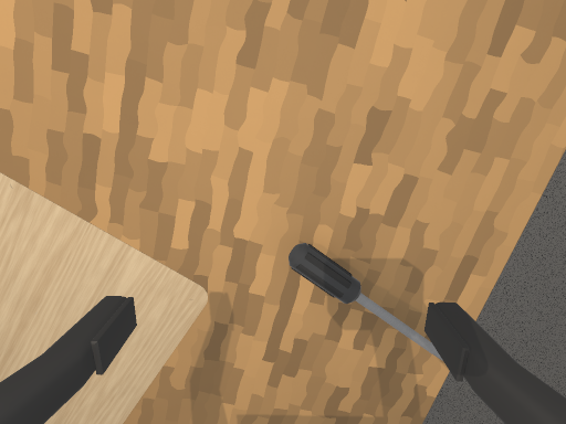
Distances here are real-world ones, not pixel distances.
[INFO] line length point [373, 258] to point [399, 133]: 3 in
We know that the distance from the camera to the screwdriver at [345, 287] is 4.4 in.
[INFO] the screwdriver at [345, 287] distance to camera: 4.4 in
